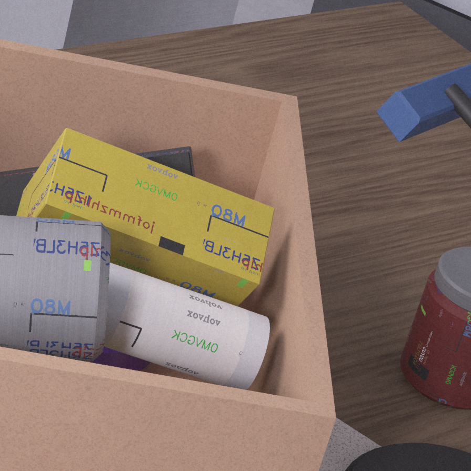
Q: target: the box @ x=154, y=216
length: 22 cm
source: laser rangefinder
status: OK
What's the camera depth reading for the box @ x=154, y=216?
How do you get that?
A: Actual size = 22.0 cm (given)
Opposite edges: (34, 174), (264, 262)
Size in pixels = sqrt((264 - 34)**2 + (262 - 174)**2) = 246 px
Focal length ~ 2020 px
Distance from the camera = focal length * actual size / size in pixels = 2020 * 22.0 / 246 = 180.7 cm
